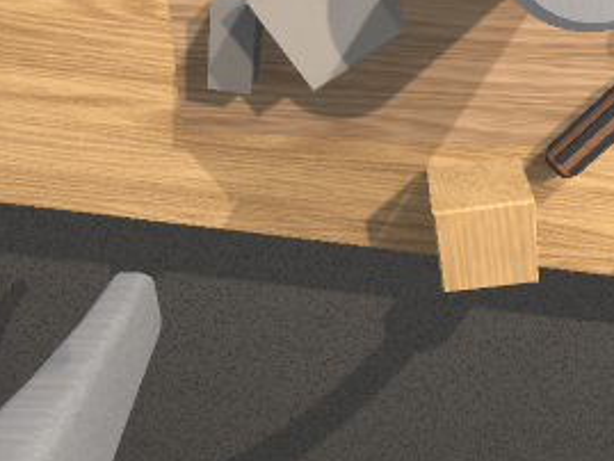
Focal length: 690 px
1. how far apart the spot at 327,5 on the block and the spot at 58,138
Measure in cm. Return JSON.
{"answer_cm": 18}
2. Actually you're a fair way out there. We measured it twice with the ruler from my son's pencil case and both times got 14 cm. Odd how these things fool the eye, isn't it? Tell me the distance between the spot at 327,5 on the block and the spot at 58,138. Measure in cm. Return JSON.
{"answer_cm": 14}
